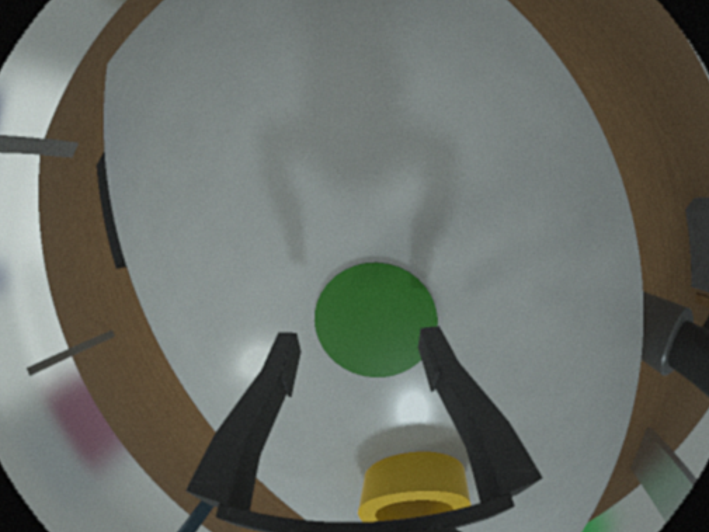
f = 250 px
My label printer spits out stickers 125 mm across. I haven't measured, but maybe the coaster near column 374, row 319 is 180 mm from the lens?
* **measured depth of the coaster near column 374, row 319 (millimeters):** 170
